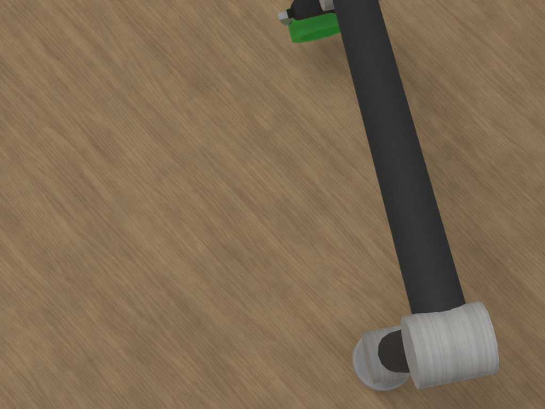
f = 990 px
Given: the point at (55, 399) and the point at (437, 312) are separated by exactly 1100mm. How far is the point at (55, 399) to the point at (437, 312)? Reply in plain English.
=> According to the information above, 1100mm.
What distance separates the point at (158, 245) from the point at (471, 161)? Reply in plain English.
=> I get 732mm.
